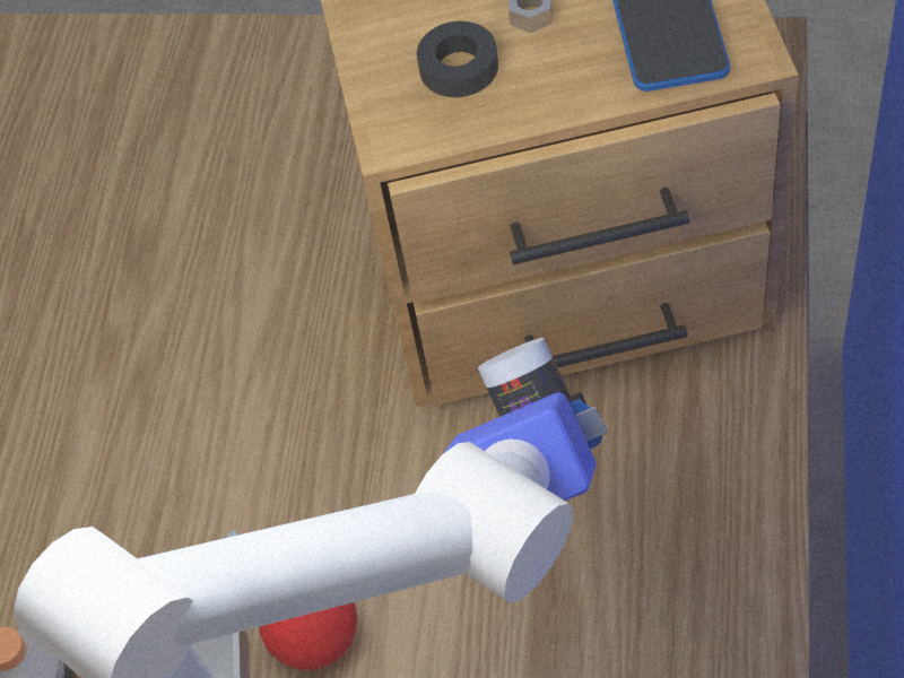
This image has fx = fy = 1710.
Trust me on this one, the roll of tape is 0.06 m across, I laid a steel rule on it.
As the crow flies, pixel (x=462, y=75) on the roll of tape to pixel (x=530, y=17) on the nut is 0.08 m.
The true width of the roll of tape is 0.06 m.
